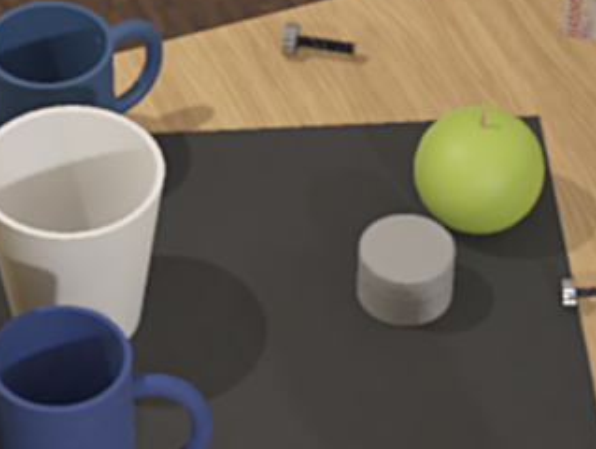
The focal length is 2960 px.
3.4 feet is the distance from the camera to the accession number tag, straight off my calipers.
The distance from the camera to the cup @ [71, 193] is 4.9 feet.
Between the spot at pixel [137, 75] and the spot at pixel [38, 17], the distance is 0.3 feet.
